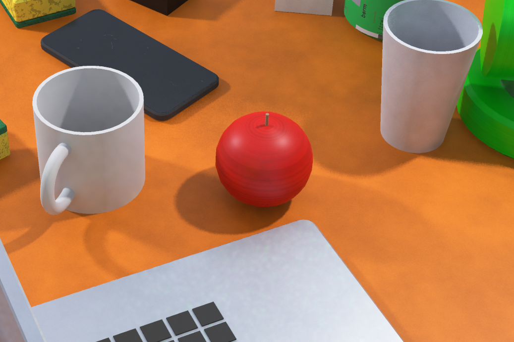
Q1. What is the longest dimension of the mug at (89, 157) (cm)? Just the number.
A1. 11.2

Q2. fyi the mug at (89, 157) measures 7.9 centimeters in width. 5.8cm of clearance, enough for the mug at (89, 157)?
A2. no

